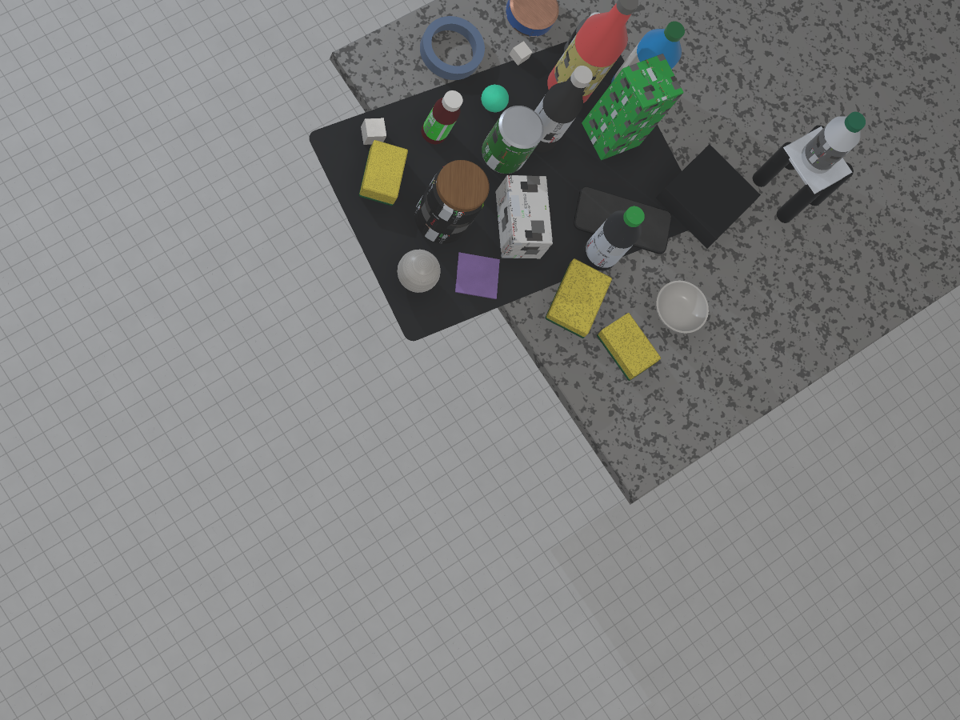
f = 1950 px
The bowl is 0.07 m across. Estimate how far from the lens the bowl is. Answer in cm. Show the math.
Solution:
Physical size ~ 7.0 cm (your figure)
Opposite edges: (662, 287), (701, 326)
Size in the image = sqrt((701 - 662)**2 + (326 - 287)**2) = 55 px
Depth = focal length * physical size / size in the image = 1950 * 7.0 / 55 = 248.2 cm
